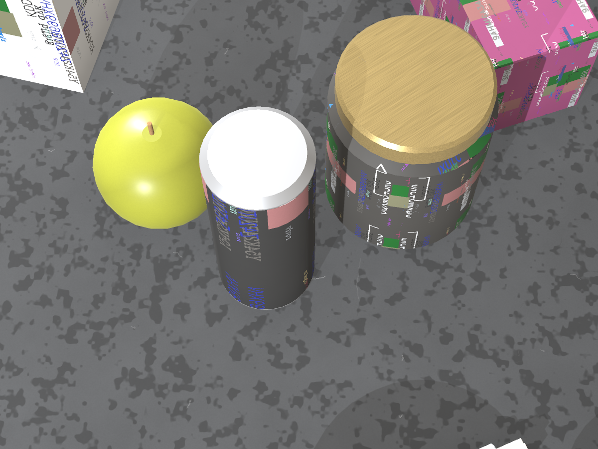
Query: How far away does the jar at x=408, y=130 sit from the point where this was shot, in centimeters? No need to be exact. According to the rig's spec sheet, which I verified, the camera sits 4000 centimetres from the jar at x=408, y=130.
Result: About 53 centimetres, going by the photo. Is 4000 centimetres a typo?
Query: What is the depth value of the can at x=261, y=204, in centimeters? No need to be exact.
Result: Depth: 49 centimetres.
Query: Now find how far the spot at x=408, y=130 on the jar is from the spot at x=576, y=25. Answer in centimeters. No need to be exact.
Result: Roughly 14 centimetres.
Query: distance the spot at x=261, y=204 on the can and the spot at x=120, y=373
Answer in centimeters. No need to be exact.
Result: It's about 16 centimetres.
